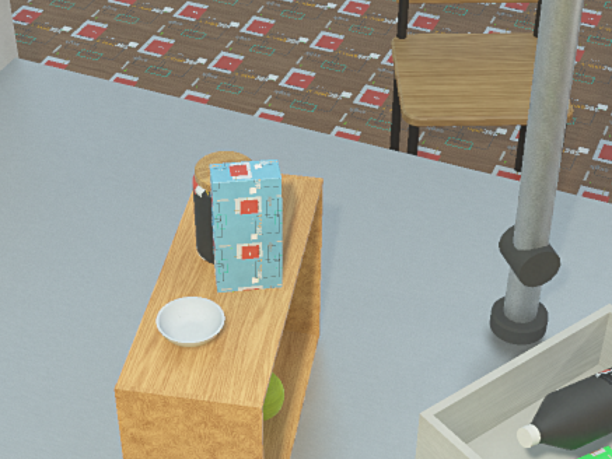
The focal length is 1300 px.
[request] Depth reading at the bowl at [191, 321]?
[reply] Its depth is about 1.71 meters.
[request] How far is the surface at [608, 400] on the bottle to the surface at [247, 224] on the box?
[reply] ~0.59 meters
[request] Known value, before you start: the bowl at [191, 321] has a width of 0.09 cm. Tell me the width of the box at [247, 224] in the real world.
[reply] Something like 0.09 meters.
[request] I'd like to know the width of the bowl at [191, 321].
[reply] 0.09 cm can't be right. It looks like about 0.09 meters.
